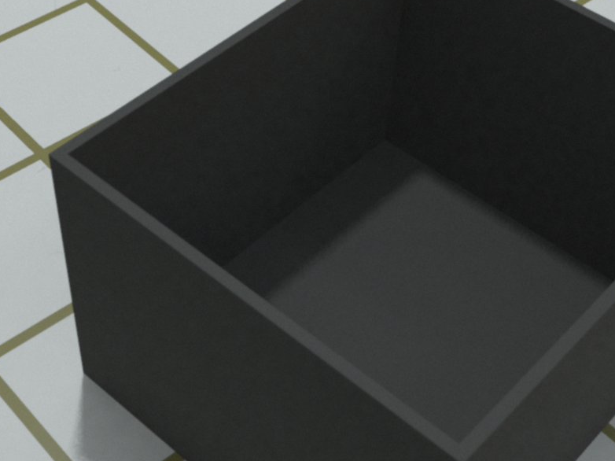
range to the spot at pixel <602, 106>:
11.6 in
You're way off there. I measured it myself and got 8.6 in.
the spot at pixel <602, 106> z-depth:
8.6 in
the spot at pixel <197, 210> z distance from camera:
8.7 in
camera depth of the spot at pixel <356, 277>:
9.4 in
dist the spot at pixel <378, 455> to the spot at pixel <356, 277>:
3.2 in
